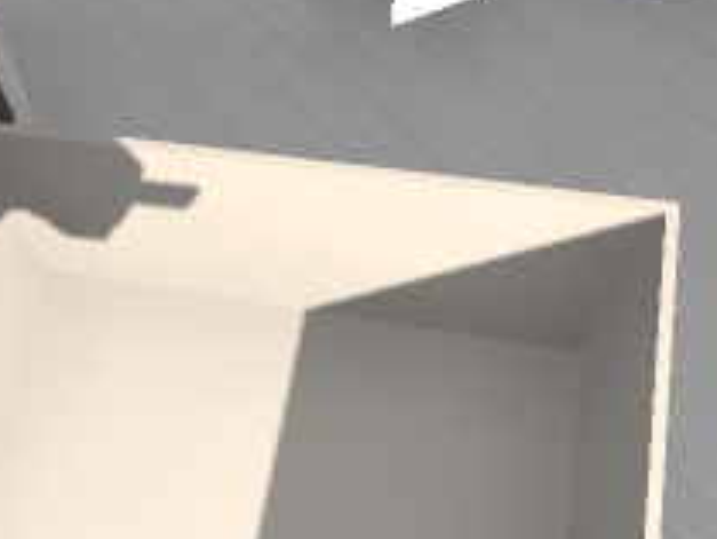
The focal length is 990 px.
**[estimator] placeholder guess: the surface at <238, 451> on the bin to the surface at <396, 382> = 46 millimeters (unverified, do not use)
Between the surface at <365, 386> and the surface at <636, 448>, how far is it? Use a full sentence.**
Between the surface at <636, 448> and the surface at <365, 386>, the distance is 99 millimeters.

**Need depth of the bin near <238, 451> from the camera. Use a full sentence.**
The range from the camera to the bin near <238, 451> is 300 millimeters.

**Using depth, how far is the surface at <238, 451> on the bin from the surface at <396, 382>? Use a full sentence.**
Going straight from the surface at <238, 451> on the bin to the surface at <396, 382> covers 53 millimeters.

